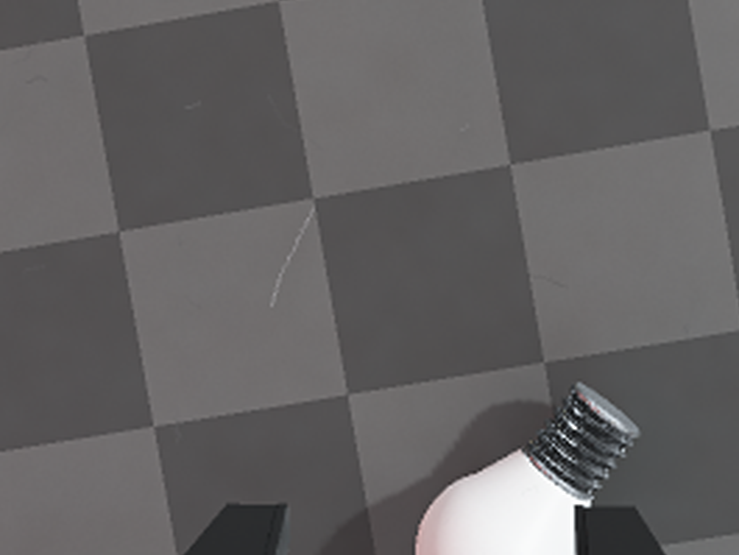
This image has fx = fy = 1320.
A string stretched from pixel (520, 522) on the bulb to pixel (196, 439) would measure 0.062 m.
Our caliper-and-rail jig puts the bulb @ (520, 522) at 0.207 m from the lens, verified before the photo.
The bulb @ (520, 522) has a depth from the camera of 0.207 m.
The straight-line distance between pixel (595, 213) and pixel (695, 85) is 0.028 m.
